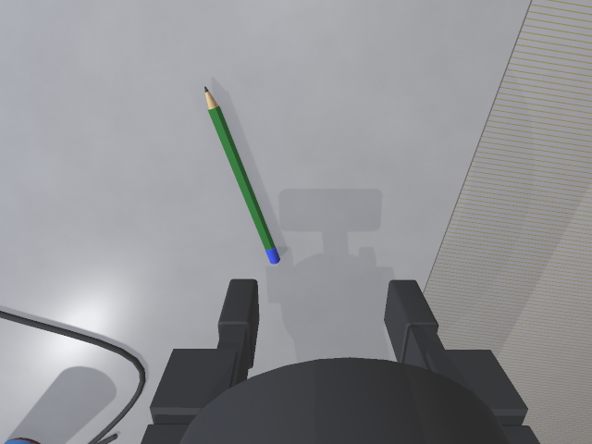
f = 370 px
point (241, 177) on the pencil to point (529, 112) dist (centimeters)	112
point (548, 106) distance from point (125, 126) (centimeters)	120
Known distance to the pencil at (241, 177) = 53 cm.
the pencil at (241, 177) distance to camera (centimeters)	53
